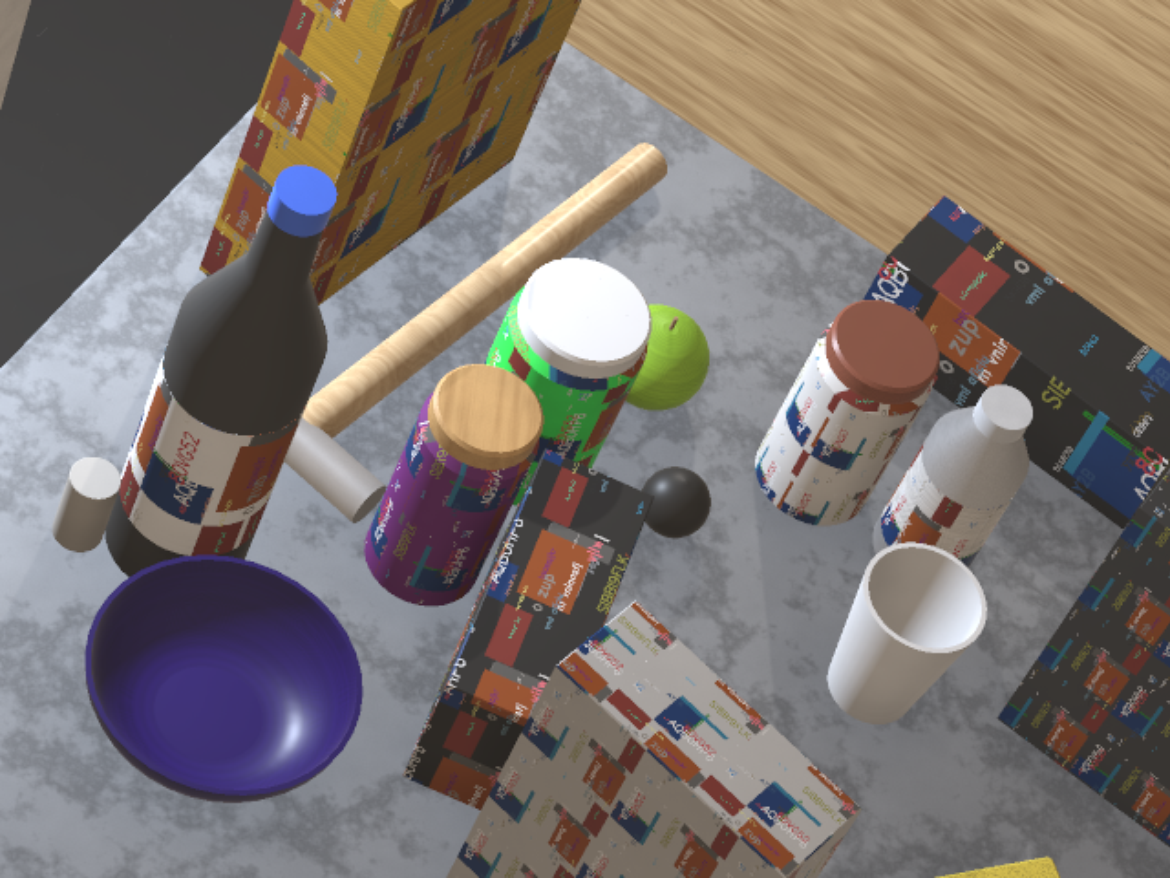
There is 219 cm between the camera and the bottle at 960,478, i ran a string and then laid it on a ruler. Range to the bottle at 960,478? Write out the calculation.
Distance from the camera = 219.0 cm (from the question)
No estimate is needed, so the answer is 219.0 cm.
